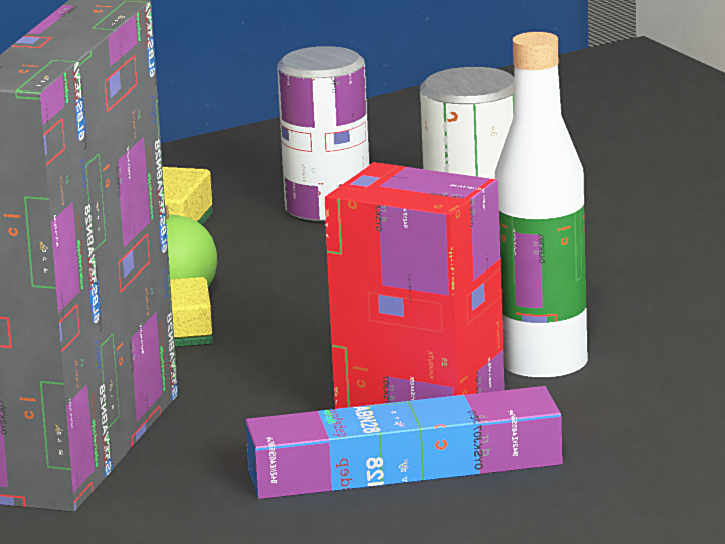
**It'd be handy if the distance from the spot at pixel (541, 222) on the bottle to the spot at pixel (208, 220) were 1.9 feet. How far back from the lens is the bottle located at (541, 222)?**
7.9 feet

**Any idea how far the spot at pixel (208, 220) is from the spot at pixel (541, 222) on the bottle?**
1.4 feet

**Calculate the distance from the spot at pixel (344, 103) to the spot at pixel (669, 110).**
1.2 feet

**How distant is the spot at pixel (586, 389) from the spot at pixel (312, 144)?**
1.3 feet

